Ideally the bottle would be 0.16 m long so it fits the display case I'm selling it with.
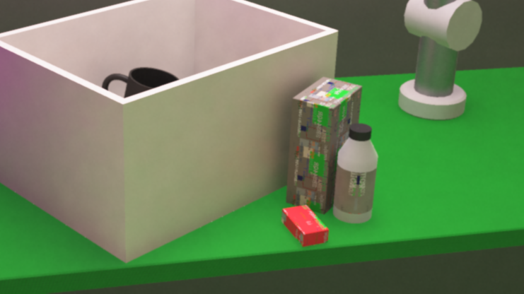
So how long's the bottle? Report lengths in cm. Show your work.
Distance ≈ 126.9 cm
Edge pixels: (351, 223), (360, 123)
Apparent span = sqrt((360 - 351)^2 + (223 - 123)^2) = 100 px
Focal length ≈ 930 px
Actual span = distance * apparent span / focal length = 126.9 * 100 / 930 = 13.6 cm
